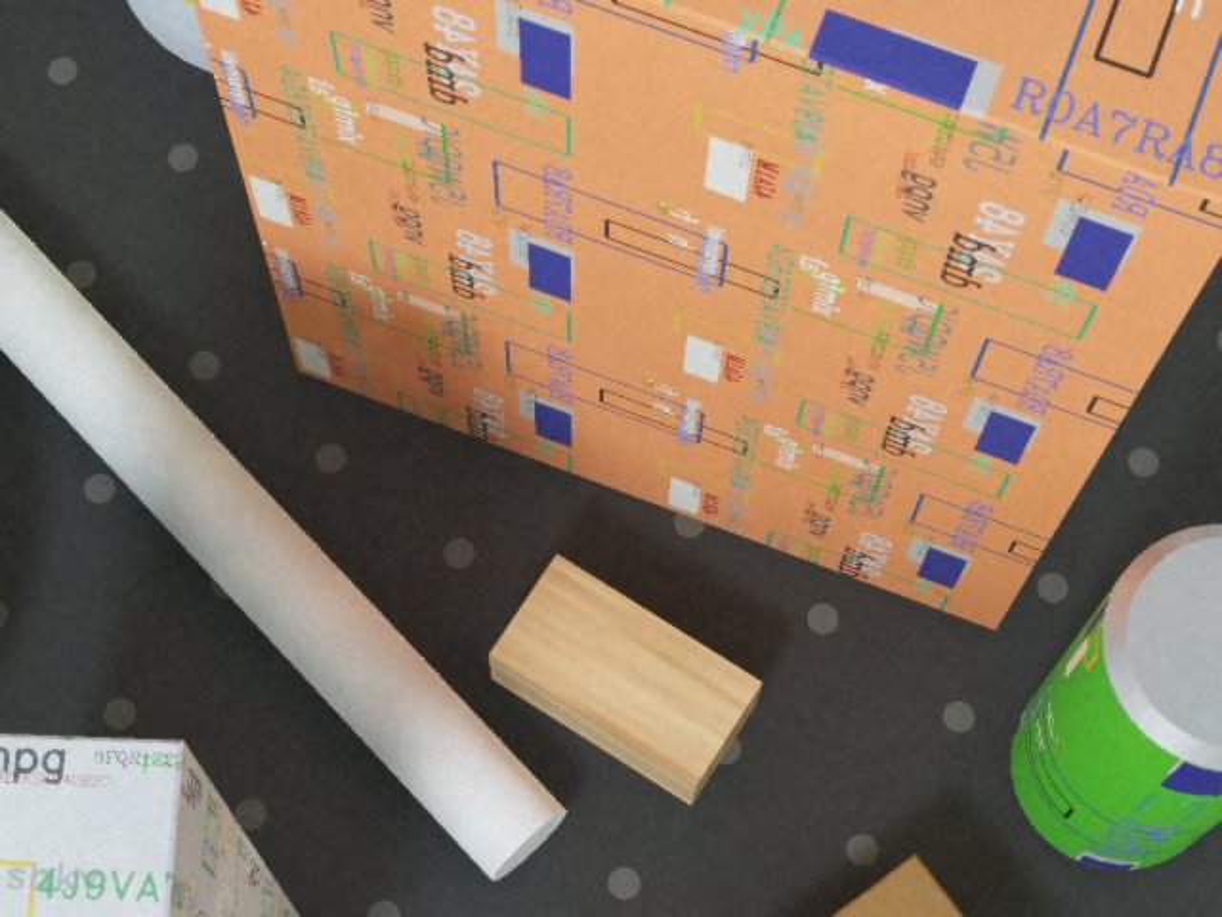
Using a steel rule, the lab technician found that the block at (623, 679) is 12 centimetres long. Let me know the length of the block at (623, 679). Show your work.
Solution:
Physical size = 12.0 cm, as given
There's nothing to calculate: the length is 12.0 cm.
